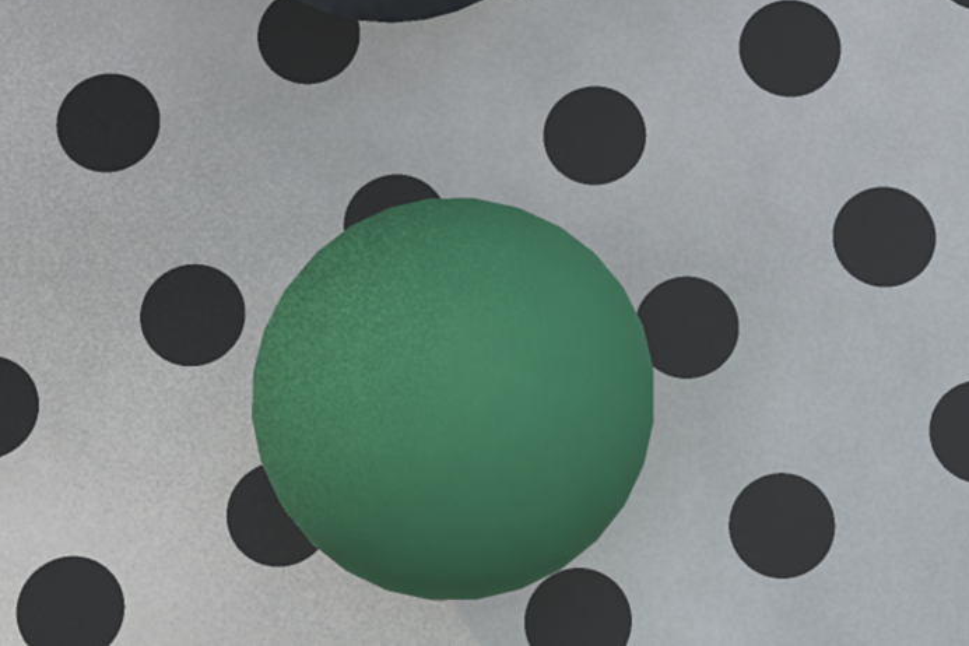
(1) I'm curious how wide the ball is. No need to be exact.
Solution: roughly 5cm
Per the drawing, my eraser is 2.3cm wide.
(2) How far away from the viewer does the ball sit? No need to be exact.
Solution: roughly 45cm
